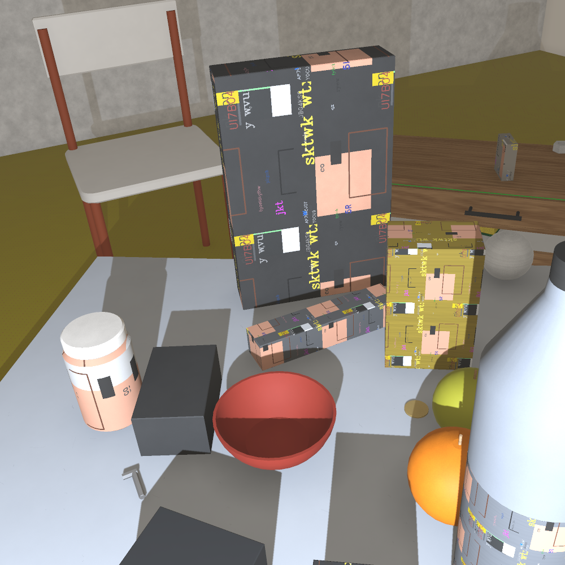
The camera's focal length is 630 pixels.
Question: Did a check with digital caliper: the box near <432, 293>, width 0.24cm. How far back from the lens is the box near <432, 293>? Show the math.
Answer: 0.24cm can't be right, so I'll go by the picture.
Real size ≈ 9.6 cm
Edges: (386, 293), (480, 295)
Apparent size = √((480 − 386)² + (295 − 293)²) = 94 px
Depth = focal length × real size ÷ apparent size = 630 × 9.6 ÷ 94 = 64.3 cm
